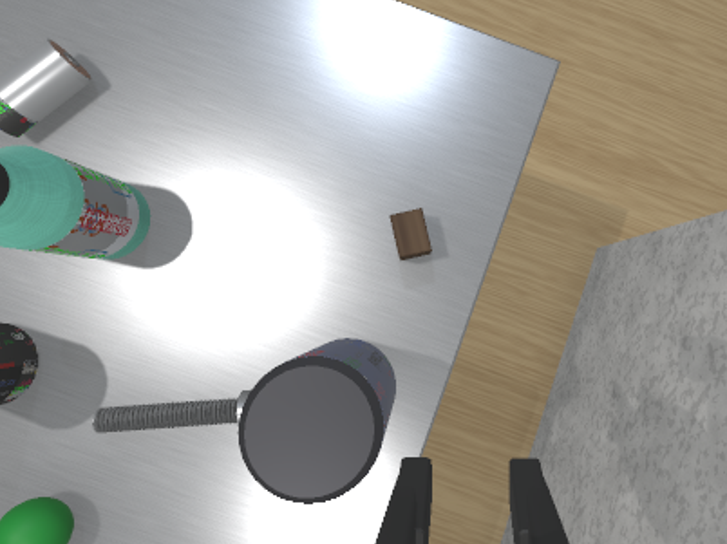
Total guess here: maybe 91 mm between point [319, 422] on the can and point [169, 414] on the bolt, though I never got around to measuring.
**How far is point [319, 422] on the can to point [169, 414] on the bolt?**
About 155 mm, straight-line.

